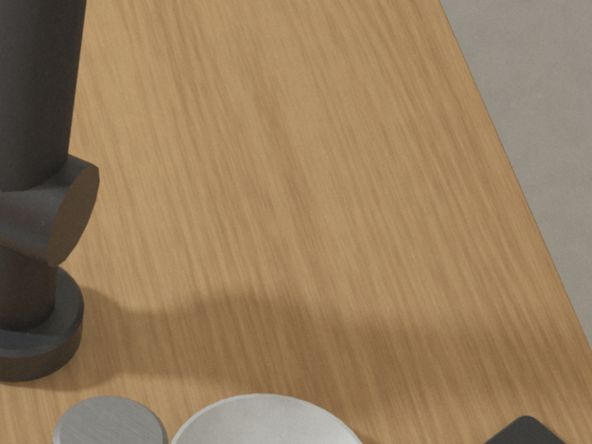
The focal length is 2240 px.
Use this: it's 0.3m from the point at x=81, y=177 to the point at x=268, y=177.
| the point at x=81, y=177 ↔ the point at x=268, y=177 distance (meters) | 0.3 |
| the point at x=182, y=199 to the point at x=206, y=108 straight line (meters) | 0.11 |
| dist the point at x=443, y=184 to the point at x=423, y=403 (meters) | 0.23 |
